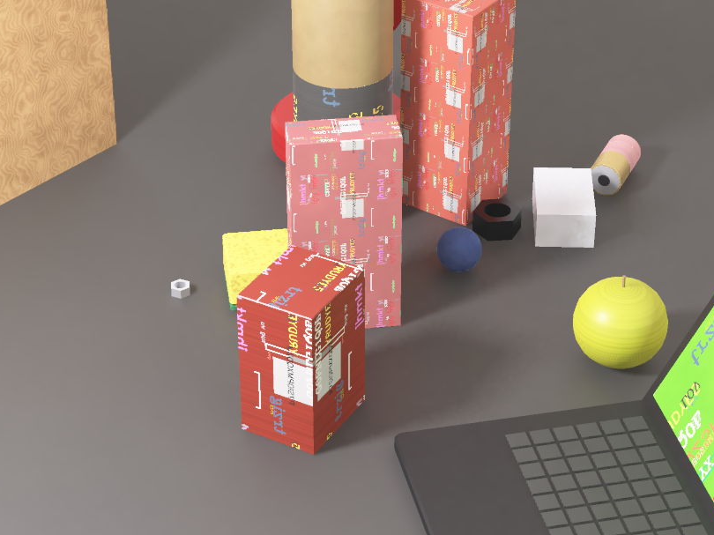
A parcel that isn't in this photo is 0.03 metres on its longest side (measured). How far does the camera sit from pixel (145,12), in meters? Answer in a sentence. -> It's about 2.21 metres away.
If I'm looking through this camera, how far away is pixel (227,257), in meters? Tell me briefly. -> Maybe 1.73 metres.
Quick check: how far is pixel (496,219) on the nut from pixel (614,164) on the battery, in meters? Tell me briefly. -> Roughly 0.14 metres in a straight line.
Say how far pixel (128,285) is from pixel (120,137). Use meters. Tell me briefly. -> Roughly 0.26 metres in a straight line.
